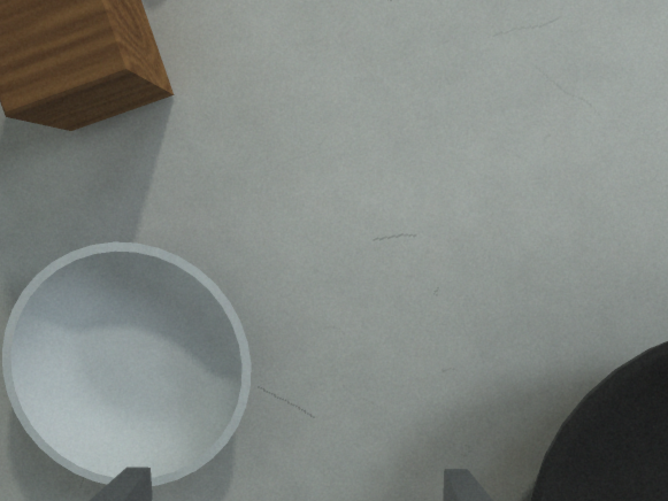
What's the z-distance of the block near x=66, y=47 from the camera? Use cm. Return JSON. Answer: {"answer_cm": 14.9}
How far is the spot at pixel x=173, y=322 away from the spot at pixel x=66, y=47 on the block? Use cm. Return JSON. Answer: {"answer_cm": 9.3}
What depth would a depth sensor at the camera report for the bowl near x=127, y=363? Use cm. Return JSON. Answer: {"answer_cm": 19.4}
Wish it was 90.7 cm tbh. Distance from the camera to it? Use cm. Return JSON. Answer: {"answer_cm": 19.4}
